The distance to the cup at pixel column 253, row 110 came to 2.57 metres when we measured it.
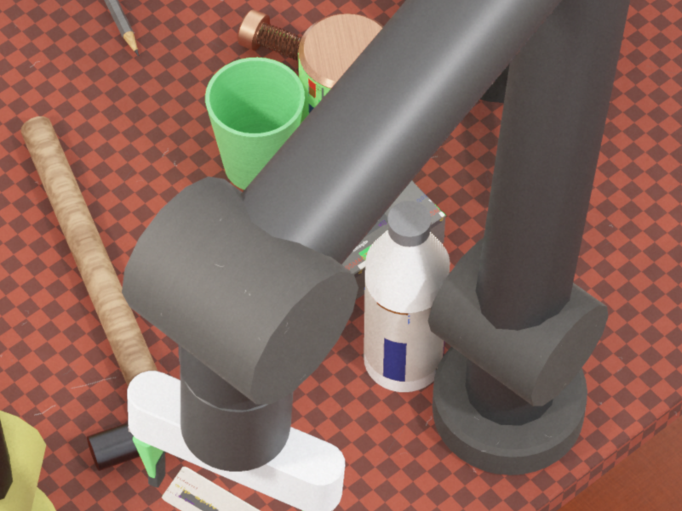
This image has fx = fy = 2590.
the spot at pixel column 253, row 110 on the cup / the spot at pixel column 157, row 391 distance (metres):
0.7
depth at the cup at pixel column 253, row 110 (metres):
2.57
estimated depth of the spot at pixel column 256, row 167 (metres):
2.52
